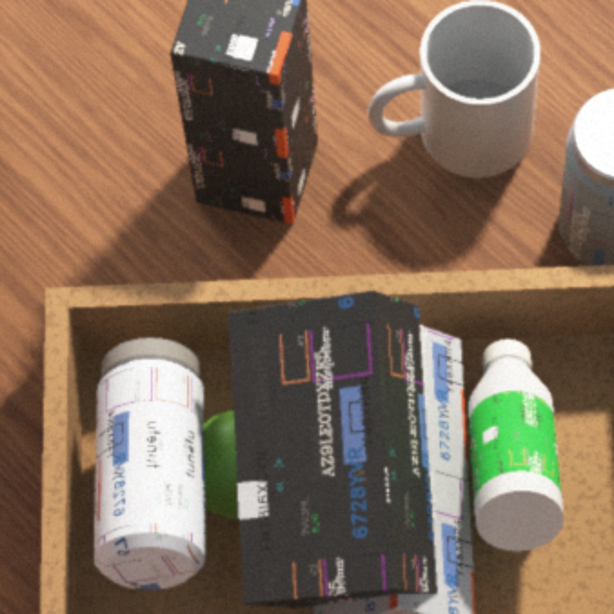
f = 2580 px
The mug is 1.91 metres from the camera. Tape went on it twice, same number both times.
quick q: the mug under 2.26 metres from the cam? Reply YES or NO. YES
